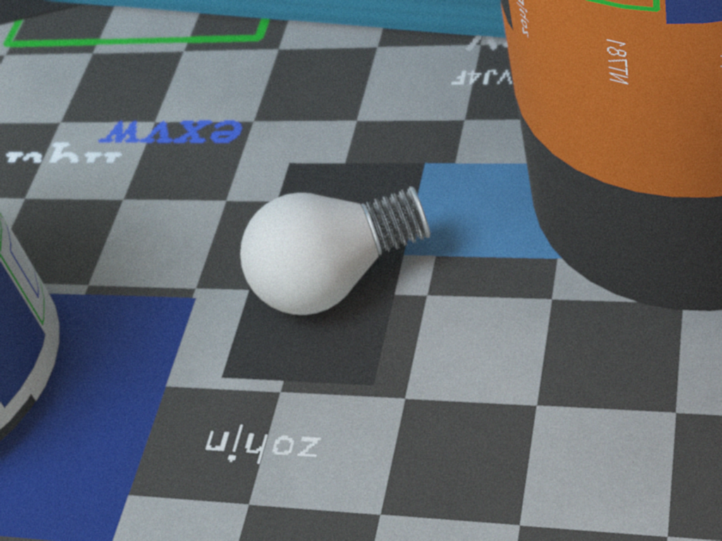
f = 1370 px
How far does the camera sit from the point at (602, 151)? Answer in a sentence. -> It's roughly 296 millimeters from the lens.
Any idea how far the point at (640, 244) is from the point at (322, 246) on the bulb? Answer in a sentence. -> I'd say 75 millimeters.
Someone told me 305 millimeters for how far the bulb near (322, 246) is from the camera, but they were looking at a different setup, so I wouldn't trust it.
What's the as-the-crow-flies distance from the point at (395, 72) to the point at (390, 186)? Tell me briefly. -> approx 46 millimeters
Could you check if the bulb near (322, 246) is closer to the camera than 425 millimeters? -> Yes
